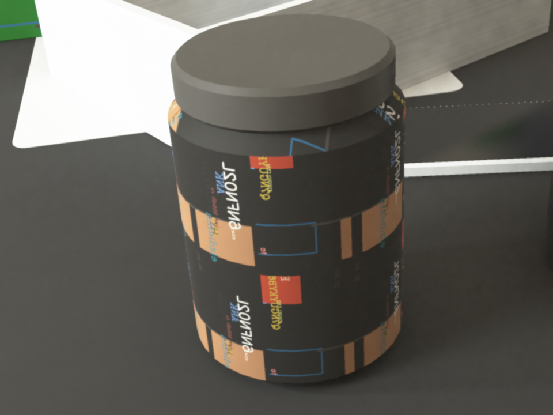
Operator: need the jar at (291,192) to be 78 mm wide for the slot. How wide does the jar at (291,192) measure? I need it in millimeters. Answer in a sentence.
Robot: For the jar at (291,192), the width is 77 mm.
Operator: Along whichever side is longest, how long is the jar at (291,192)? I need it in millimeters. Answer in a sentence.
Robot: The true length of the jar at (291,192), not its pixel size, is 133 mm.
